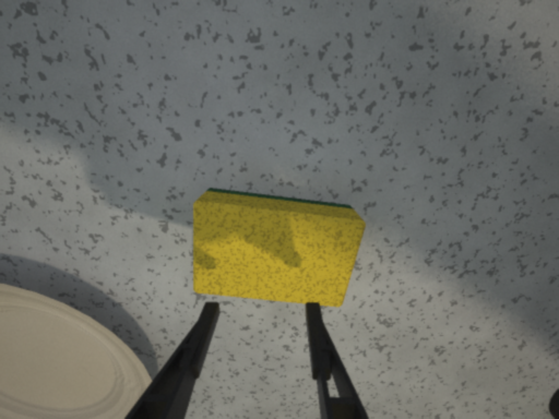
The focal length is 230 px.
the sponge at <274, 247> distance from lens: 12.2 centimeters
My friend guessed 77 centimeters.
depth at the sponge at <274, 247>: 12.2 centimeters
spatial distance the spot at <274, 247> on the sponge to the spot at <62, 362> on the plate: 20.9 centimeters
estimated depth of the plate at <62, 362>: 18.5 centimeters
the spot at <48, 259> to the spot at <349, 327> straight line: 21.9 centimeters
